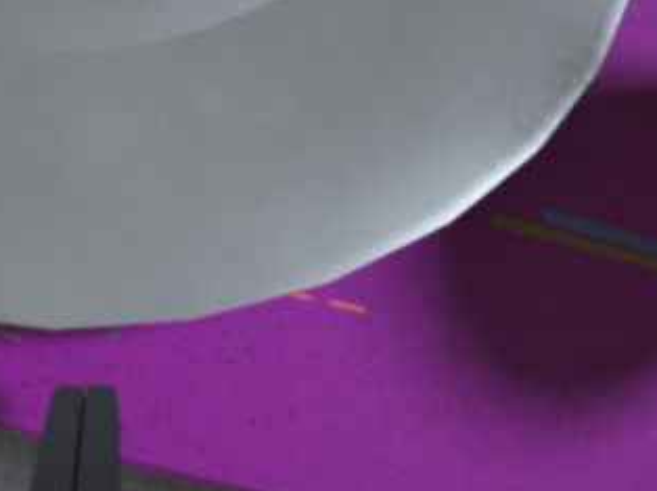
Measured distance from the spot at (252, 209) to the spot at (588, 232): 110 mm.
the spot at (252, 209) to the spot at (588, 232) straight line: 110 mm
